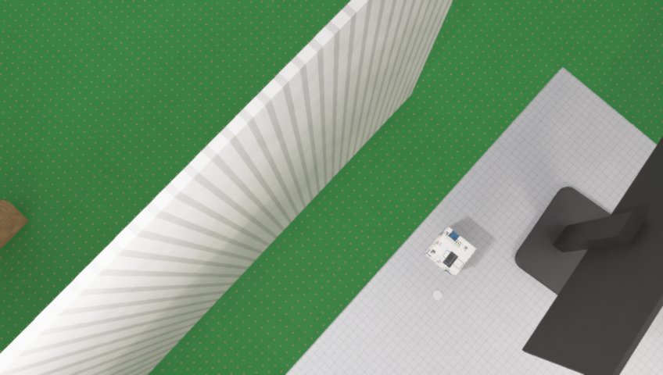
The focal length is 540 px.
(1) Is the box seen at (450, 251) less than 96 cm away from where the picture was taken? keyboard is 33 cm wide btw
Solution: Nope.
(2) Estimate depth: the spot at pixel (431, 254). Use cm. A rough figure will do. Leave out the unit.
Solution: 114
